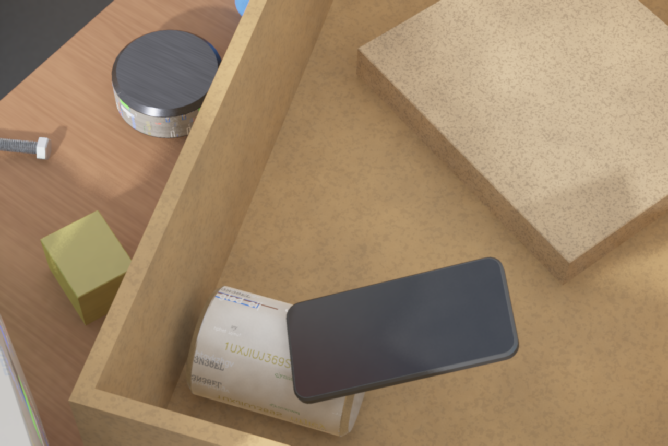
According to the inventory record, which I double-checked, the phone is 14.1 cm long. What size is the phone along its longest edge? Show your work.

True size ≈ 14.1 cm (from the question)
There's nothing to calculate: the length is 14.1 cm.
